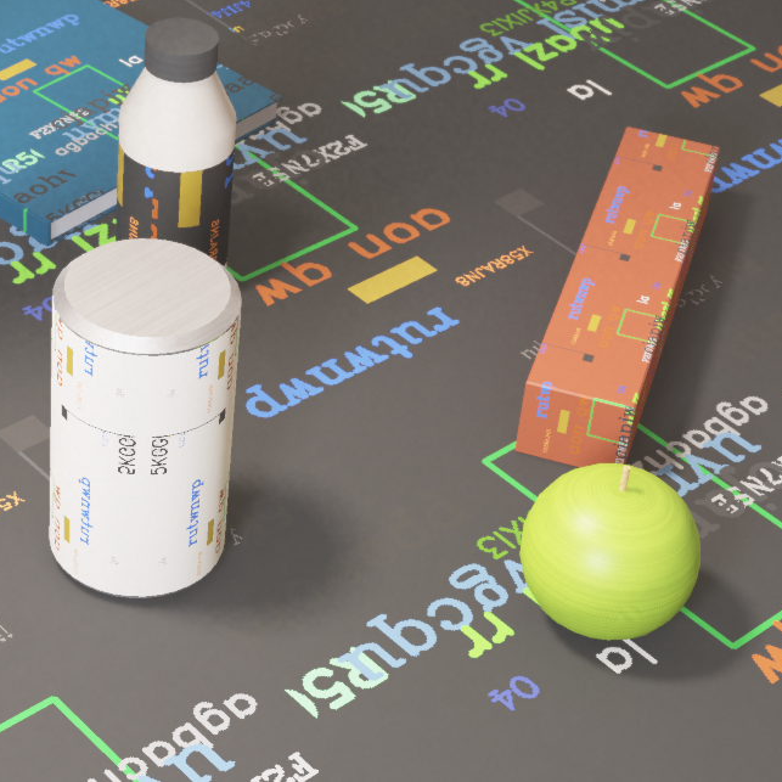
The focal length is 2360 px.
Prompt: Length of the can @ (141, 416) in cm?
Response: 13.3

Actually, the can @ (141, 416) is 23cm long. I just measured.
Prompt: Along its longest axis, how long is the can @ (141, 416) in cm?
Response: 23

